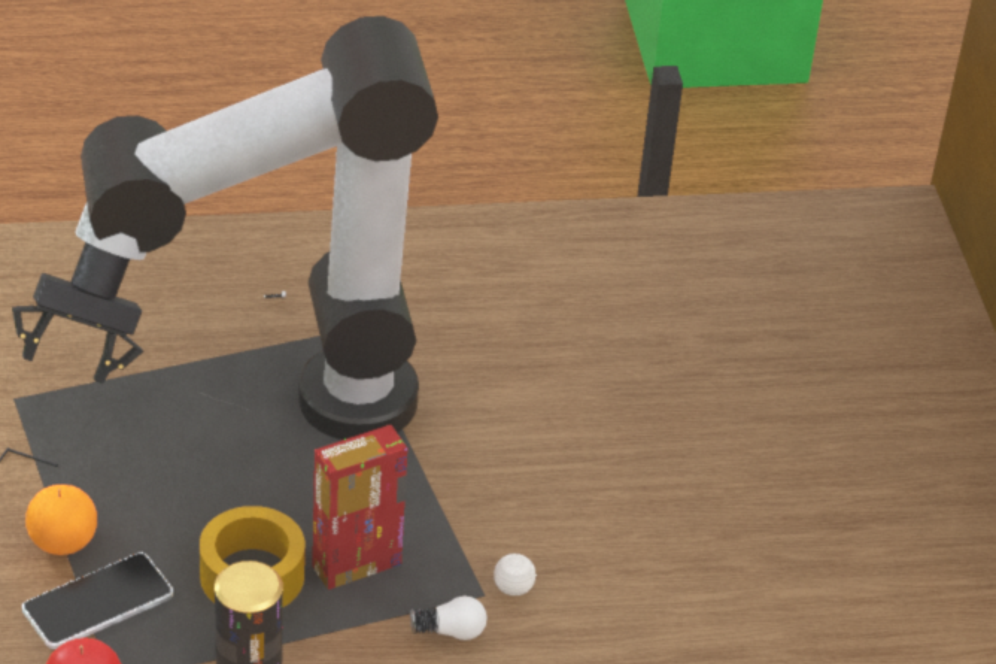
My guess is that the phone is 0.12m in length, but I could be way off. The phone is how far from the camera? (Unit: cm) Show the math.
Physical span ≈ 14.1 cm
Edges: (35, 627), (159, 573)
Span in the image = √((159 − 35)² + (627 − 573)²) = 135 px
Focal length ≈ 2570 px
Distance = focal length × physical span / span in the image = 2570 × 14.1 / 135 = 268.4 cm
